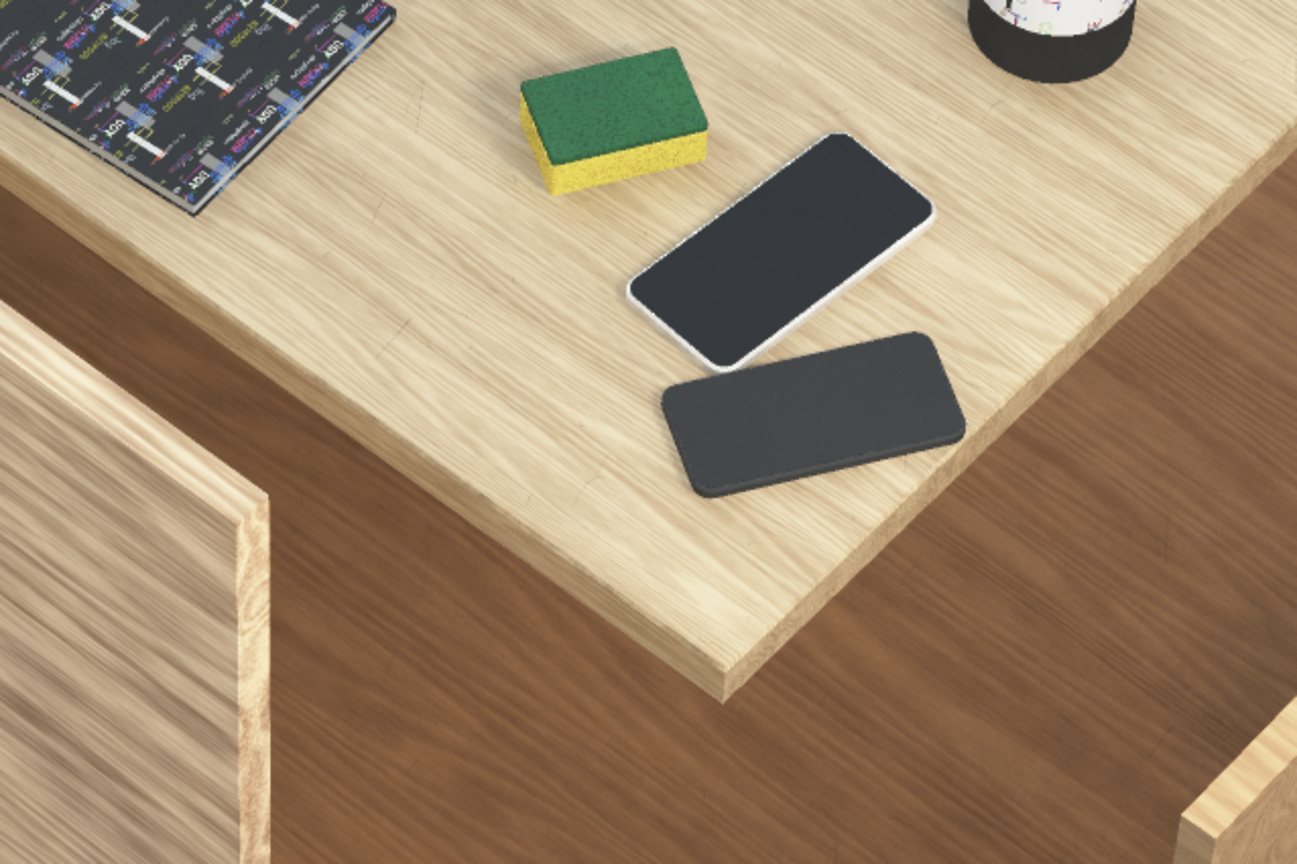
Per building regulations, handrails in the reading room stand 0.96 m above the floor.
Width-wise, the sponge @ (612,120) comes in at 0.06 m.
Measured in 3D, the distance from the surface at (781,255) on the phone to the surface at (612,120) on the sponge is 0.11 m.
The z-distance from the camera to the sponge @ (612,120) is 3.74 m.
